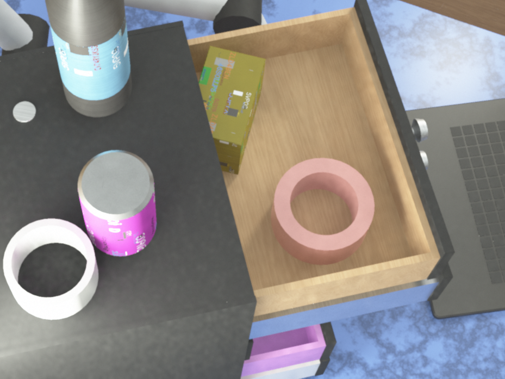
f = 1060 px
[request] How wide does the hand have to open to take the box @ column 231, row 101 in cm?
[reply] 5.7 cm
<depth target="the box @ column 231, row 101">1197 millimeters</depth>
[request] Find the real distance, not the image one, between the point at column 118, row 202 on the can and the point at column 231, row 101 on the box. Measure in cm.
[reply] 24.2 cm
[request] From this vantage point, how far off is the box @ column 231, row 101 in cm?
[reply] 119.7 cm
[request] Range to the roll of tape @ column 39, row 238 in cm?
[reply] 109.9 cm
